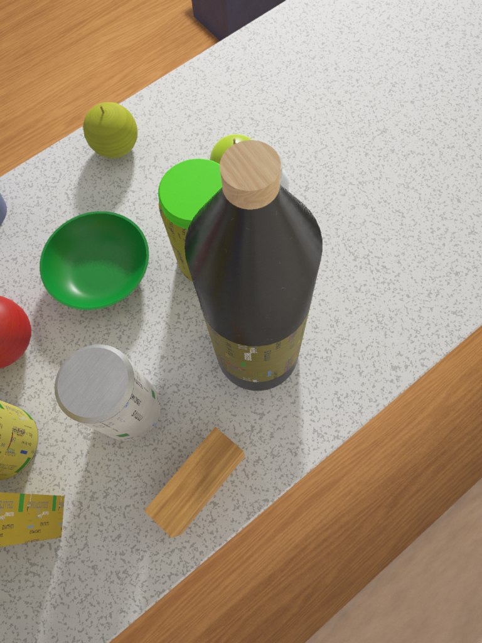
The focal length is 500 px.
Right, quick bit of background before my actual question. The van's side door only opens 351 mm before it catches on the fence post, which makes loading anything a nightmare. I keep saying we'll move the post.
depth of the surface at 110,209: 606 mm
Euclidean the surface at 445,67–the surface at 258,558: 1024 mm
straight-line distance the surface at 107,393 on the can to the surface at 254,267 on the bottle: 187 mm
